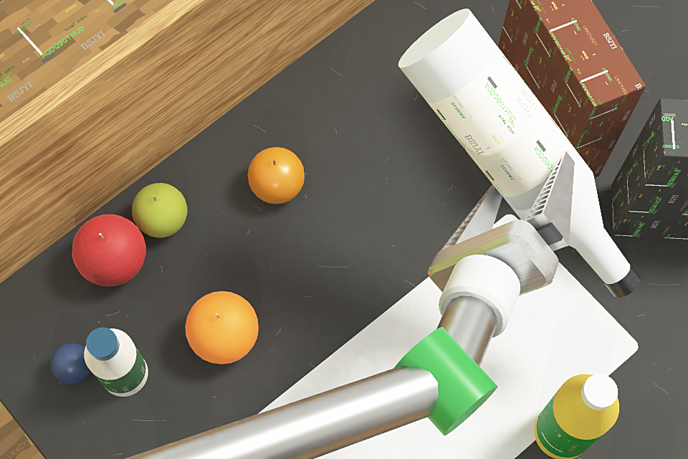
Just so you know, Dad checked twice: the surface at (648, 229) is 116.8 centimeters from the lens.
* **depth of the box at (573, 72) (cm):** 103.7
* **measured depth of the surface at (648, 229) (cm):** 116.8
